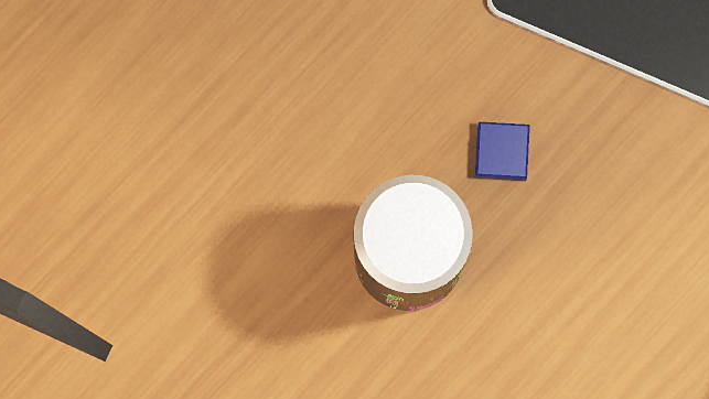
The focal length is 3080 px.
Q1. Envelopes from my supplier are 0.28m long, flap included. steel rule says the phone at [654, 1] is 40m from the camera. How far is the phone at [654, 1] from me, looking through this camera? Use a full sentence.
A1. Roughly 1.51m. The 40m figure must have the wrong number or unit.

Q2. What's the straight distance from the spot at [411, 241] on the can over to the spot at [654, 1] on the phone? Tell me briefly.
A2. I'd say 0.22m.

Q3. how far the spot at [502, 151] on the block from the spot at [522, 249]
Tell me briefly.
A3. Around 0.05m, point to point.

